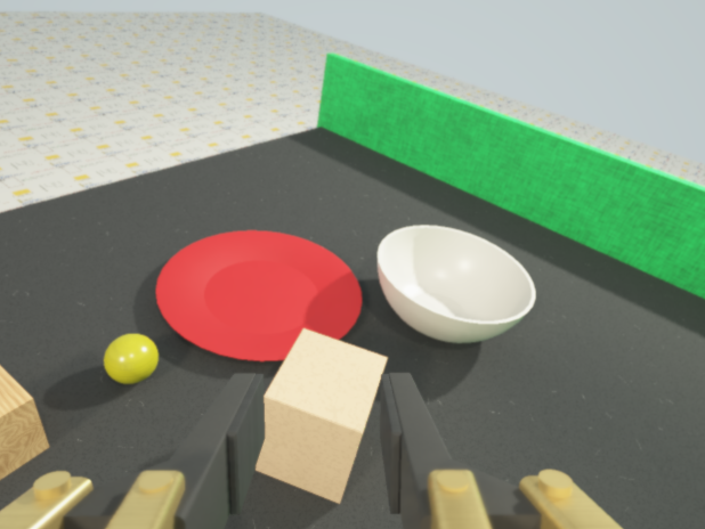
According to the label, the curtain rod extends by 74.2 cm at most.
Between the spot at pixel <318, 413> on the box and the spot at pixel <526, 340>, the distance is 33.6 cm.
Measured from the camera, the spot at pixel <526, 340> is 55.8 cm away.
